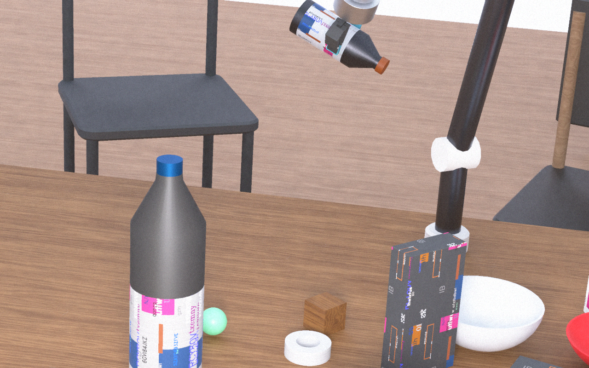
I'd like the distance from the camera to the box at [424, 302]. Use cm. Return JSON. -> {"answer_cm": 160}
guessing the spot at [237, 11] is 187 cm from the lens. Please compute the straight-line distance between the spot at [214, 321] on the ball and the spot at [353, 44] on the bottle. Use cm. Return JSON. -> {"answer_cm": 74}
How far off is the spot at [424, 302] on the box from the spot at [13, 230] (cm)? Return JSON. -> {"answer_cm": 73}
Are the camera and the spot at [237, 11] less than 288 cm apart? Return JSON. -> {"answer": false}
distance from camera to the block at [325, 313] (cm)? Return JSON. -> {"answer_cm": 172}
